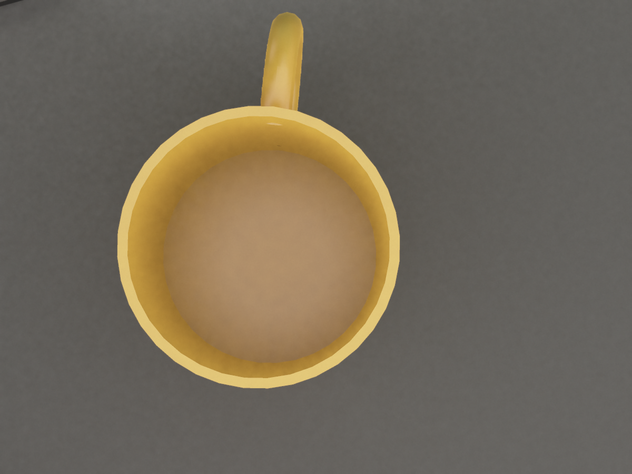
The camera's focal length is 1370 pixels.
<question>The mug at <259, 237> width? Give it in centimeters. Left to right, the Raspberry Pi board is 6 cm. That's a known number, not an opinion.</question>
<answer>8.1</answer>
